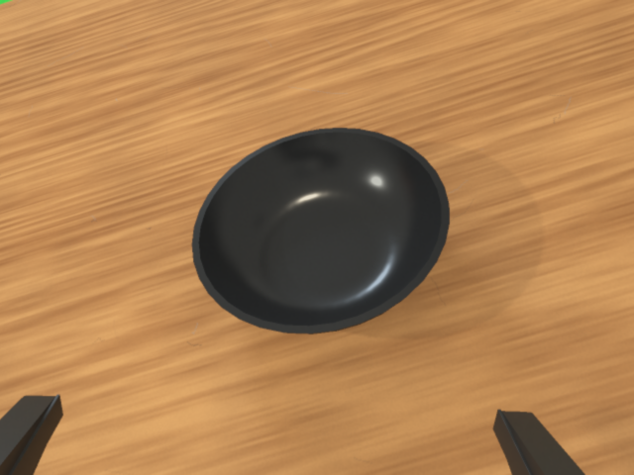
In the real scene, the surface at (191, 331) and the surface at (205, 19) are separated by 9.8 inches, point to point.
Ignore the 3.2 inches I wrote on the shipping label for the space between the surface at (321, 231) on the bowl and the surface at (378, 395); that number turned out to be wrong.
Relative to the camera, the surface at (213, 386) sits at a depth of 8.1 inches.
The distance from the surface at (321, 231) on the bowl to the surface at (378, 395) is 3 inches.
